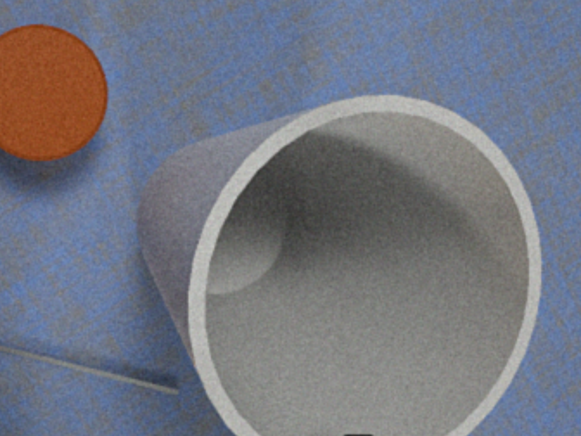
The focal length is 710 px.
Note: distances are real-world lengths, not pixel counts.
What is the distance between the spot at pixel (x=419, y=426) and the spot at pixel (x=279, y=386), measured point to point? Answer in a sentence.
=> It's about 34 millimetres.
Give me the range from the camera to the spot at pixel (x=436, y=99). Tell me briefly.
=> About 259 millimetres.
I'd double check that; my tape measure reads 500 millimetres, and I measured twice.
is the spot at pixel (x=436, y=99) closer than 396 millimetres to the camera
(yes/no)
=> no
